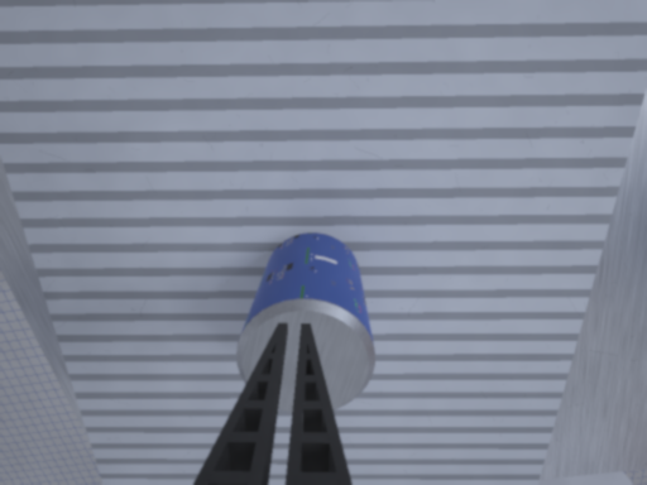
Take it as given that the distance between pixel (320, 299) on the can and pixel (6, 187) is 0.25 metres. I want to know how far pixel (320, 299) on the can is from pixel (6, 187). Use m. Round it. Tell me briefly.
0.25 metres, going by the figure you gave.

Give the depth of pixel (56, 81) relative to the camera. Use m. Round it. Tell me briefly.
The camera is 0.24 metres from pixel (56, 81).

